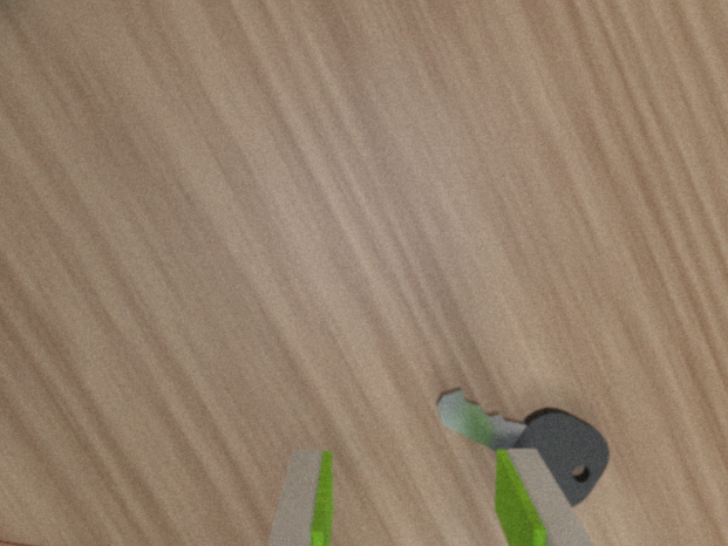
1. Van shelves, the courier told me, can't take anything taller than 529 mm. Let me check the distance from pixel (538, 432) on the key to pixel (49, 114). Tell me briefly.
About 122 mm apart.
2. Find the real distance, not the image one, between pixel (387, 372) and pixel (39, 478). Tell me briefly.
~82 mm
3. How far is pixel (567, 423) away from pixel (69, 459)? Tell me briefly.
Just about 111 mm.
